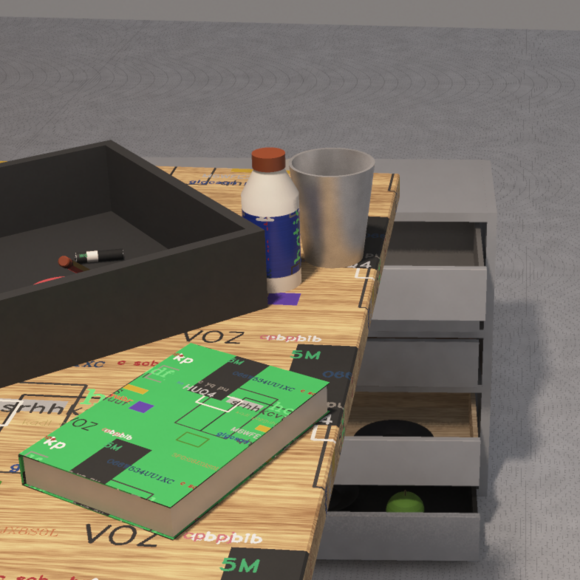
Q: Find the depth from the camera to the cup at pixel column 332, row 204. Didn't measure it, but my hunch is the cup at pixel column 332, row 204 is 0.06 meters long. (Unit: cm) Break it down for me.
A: Real size ≈ 11.9 cm
Edge pixels: (331, 148), (331, 267)
Apparent size = 267 − 148 = 119 px
Focal length ≈ 1390 px
Distance = focal length × real size / apparent size = 1390 × 11.9 / 119 = 139.0 cm
